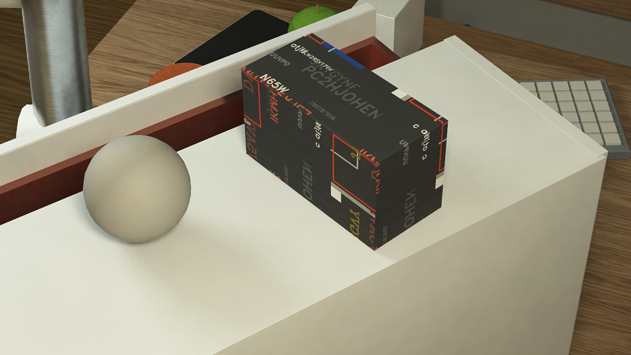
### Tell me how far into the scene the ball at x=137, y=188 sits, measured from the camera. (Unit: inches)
28.9

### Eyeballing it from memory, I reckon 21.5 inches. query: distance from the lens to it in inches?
28.9

